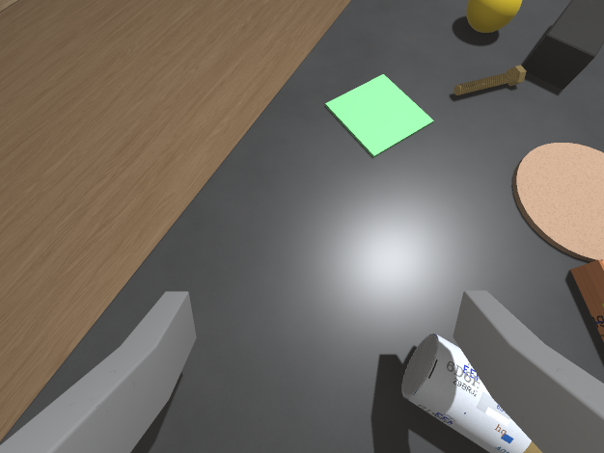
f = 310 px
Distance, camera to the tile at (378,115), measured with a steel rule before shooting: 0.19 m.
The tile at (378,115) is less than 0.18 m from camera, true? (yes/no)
No
